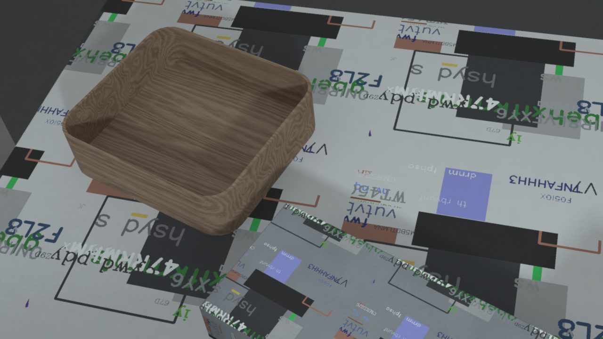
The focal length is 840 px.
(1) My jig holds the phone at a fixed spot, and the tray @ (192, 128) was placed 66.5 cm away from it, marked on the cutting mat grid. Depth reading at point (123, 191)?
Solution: 63 cm
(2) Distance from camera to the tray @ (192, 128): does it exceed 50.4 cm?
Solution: Yes
